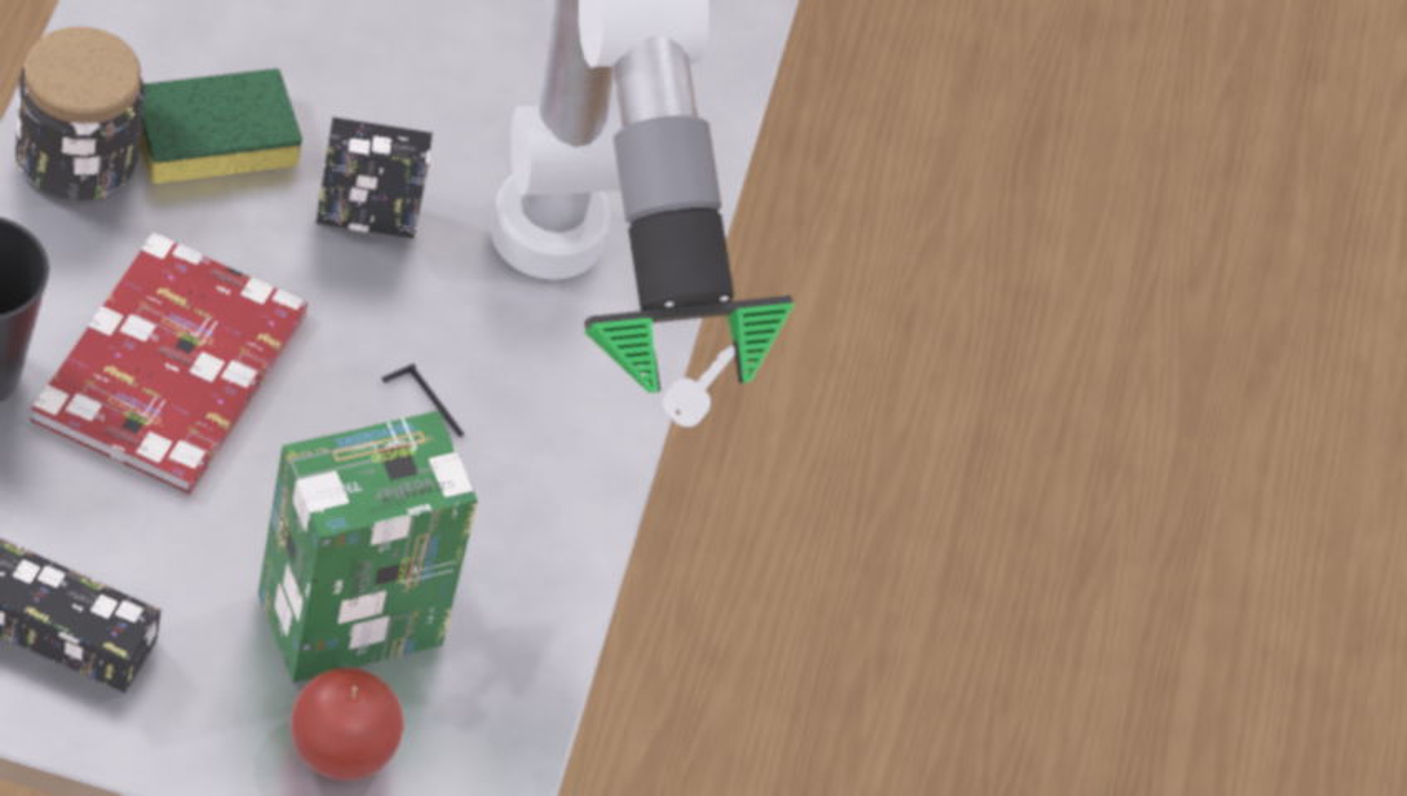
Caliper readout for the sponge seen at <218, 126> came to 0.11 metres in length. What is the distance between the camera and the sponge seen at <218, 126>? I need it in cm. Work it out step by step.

Physical span = 11.0 cm, as given
Opposite edges: (140, 134), (293, 115)
Apparent span = √((293 - 140)² + (134 - 115)²) = 154 px
Focal length ≈ 3740 px
Depth = focal length × physical span / apparent span = 3740 × 11.0 / 154 = 267.1 cm
